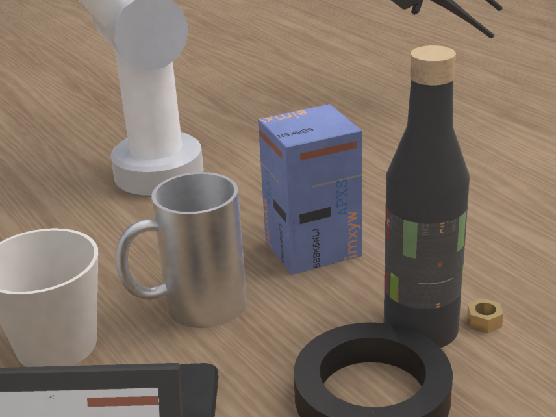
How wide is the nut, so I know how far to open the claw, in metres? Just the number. 0.028
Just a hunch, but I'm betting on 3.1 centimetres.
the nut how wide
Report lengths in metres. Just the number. 0.028
